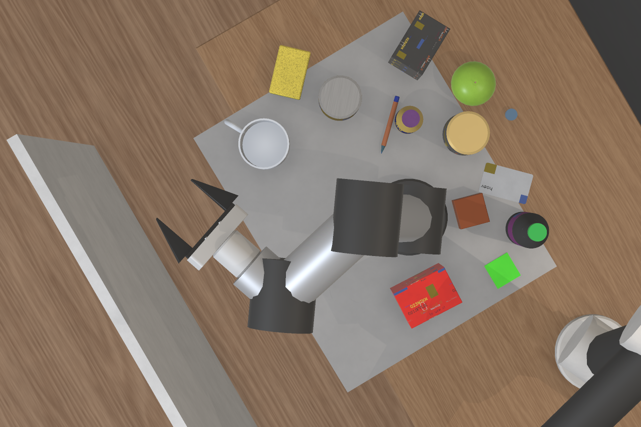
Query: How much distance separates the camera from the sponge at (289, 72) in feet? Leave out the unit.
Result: 10.7
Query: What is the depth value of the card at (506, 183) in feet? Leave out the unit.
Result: 10.8
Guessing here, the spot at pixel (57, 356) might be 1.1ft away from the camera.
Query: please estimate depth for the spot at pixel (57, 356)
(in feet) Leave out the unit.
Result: 13.8
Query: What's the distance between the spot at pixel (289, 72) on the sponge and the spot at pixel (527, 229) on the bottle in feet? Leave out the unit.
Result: 1.7
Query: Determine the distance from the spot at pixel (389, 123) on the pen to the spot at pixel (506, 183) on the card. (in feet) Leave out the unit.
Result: 0.8
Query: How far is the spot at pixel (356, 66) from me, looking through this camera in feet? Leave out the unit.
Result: 10.8
